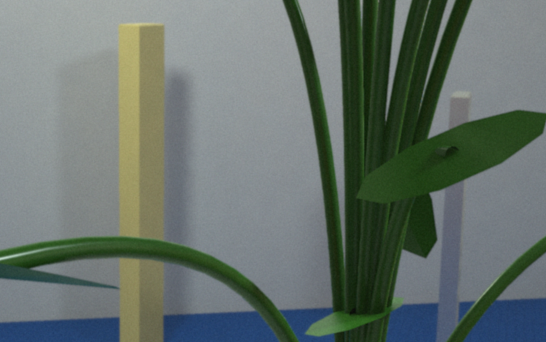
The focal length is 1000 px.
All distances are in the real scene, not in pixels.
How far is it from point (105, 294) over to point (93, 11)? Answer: 907 millimeters
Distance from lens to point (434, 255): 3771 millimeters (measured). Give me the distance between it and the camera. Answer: 3771 millimeters
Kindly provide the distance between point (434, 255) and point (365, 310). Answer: 3561 millimeters
